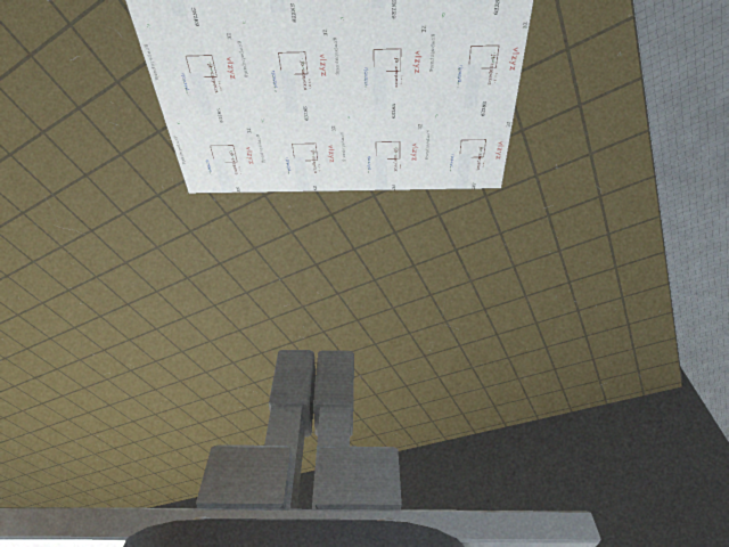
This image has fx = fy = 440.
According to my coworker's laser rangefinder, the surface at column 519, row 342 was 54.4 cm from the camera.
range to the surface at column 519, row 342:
54.4 cm
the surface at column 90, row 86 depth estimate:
36.9 cm
